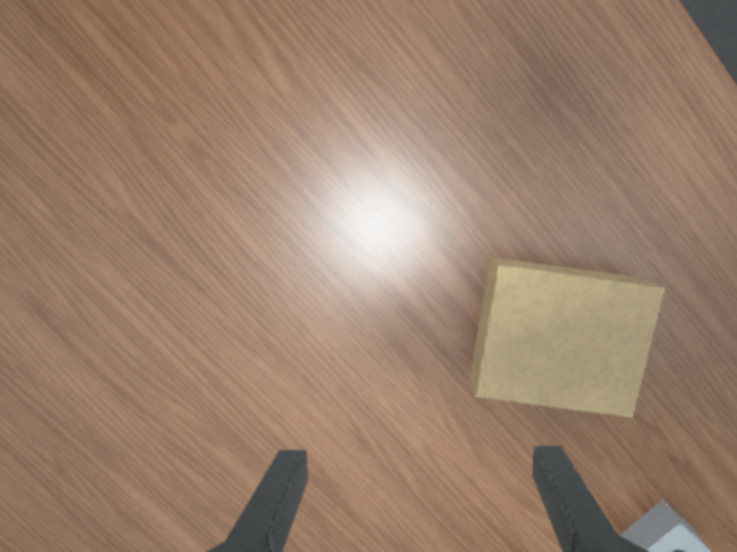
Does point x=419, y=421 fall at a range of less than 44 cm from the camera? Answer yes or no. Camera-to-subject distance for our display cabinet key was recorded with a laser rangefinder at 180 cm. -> Yes.
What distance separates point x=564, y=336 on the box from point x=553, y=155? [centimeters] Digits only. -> 12.1
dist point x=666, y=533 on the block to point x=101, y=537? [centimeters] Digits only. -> 44.2
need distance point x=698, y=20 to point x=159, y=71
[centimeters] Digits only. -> 100.2
